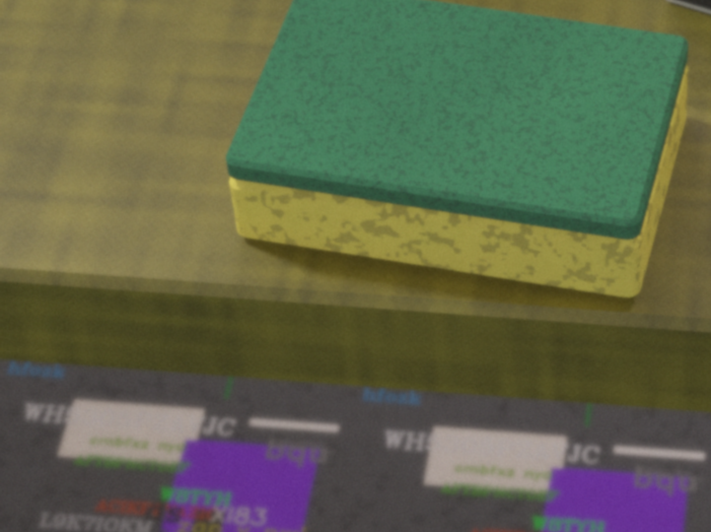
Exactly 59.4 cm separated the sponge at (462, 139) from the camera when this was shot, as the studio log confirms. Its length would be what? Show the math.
Depth ≈ 59.4 cm (from the question)
Edge pixels: (248, 102), (672, 169)
Span in the image = √((672 - 248)² + (169 - 102)²) = 429 px
Focal length ≈ 2600 px
True span = depth · span in the image / focal length = 59.4 · 429 / 2600 = 9.8 cm
